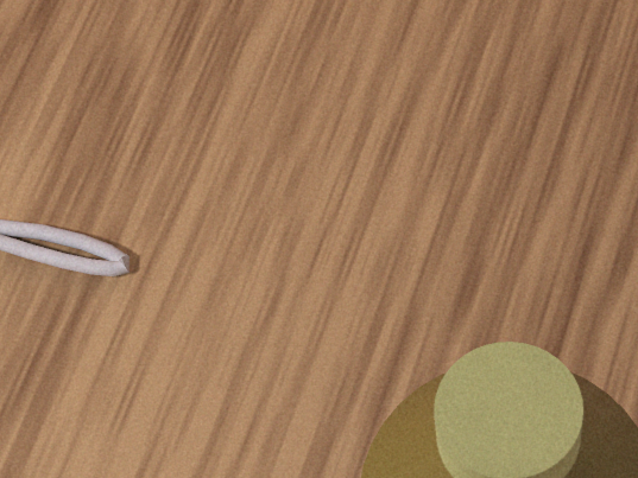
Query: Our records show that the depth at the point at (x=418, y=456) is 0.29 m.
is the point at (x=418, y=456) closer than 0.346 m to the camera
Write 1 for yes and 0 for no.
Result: 1
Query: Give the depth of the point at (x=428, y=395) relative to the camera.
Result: Approx. 0.306 m
